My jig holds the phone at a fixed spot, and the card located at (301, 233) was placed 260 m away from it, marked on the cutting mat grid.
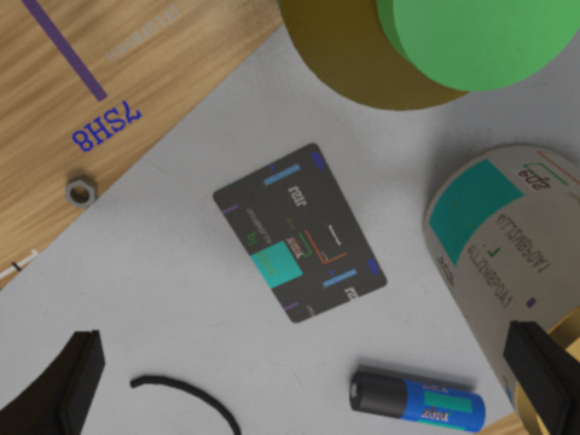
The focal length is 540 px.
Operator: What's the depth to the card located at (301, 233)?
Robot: About 260 mm, going by the photo. Is 260 m a typo?
